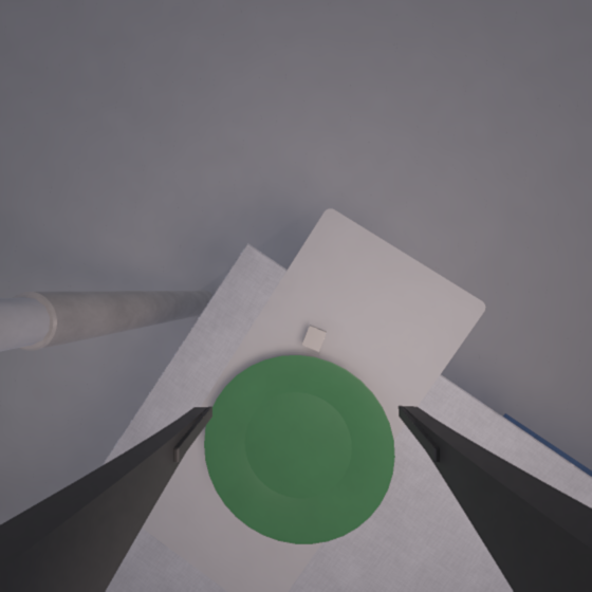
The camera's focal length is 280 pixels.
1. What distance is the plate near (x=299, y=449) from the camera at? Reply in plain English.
Depth: 40.2 cm.
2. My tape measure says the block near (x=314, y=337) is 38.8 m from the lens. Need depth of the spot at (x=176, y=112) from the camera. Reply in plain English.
It's roughly 103.8 cm from the lens.
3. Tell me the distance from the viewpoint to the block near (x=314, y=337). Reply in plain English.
I think there's been a mix-up: it looks like 38.8 cm, not 38.8 m.
